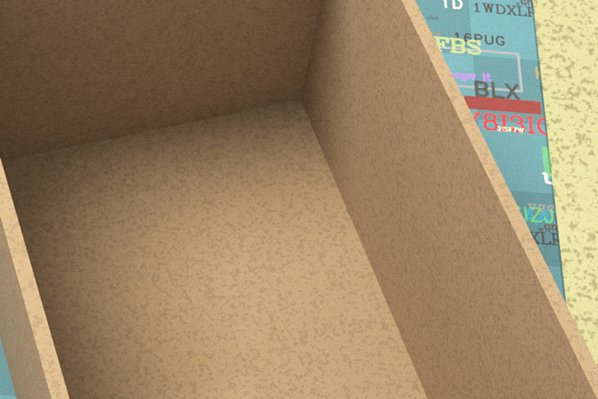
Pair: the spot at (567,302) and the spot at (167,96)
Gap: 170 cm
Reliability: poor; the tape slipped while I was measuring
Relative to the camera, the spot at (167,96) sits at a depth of 76 cm.
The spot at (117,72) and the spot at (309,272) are 14.3 cm apart.
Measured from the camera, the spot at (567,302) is 152.4 cm away.
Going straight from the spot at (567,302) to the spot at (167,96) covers 86 cm.
